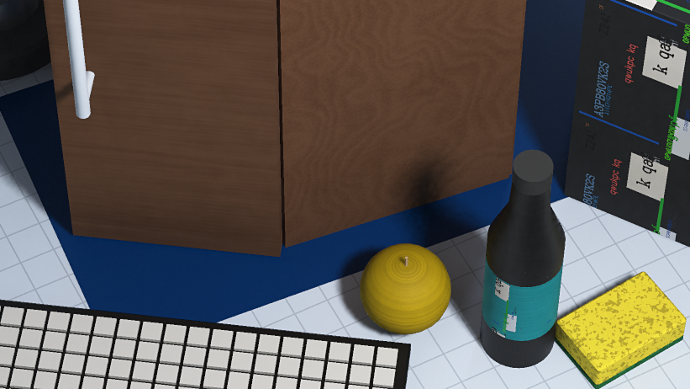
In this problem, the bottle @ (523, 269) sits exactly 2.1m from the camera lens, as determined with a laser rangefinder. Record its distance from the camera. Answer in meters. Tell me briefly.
Depth: 2.1m.
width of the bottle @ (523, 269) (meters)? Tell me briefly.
0.06m
